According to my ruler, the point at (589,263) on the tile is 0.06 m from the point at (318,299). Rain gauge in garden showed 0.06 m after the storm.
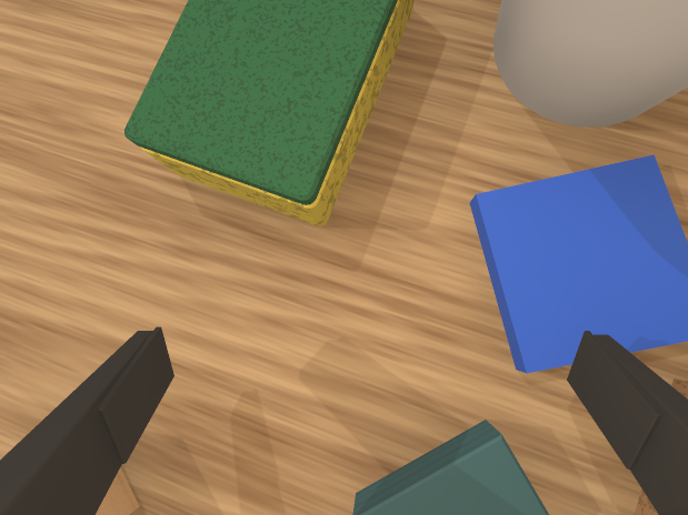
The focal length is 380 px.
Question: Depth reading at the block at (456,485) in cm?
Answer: 7.1

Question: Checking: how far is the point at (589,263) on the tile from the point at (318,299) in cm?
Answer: 6

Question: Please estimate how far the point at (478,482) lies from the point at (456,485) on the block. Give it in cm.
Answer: 0.4

